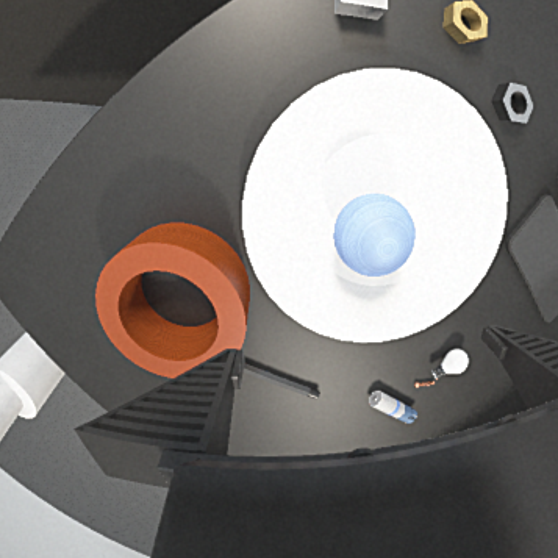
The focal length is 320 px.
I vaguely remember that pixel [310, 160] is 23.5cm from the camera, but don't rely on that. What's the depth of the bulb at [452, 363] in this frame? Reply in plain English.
Its depth is about 28cm.

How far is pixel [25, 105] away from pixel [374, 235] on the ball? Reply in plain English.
My estimate is 147.1cm.

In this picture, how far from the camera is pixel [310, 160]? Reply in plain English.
It's 20.9cm away.

